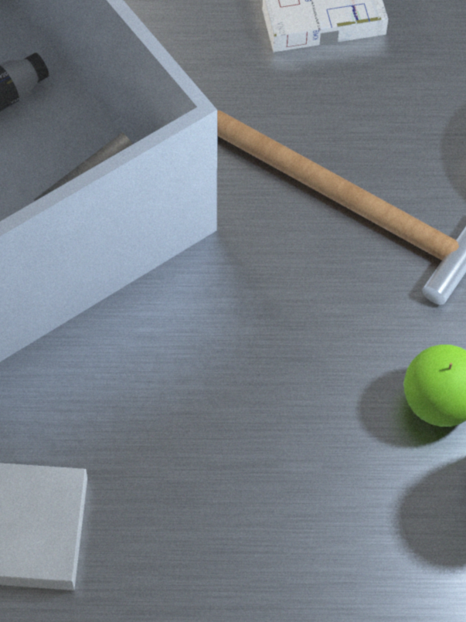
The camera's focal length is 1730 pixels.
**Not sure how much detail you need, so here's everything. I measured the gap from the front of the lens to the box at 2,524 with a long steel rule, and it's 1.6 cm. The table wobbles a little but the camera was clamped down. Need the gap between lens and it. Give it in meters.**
That 1.6 cm doesn't fit this picture. I'd estimate 1.62 meters.

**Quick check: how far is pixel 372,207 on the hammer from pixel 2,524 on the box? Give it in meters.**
0.5 meters

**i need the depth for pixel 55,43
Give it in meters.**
1.9 meters

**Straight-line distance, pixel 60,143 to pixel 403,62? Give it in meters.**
0.39 meters

